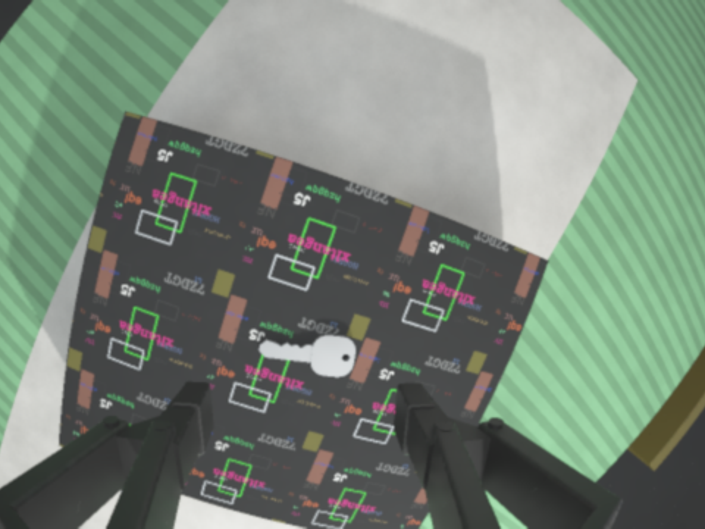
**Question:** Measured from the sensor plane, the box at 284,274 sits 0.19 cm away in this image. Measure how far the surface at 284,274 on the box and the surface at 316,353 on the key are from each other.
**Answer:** That's roughly 0.04 m.

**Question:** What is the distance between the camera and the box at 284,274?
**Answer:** That 0.19 cm doesn't fit this picture. I'd estimate 0.19 m.

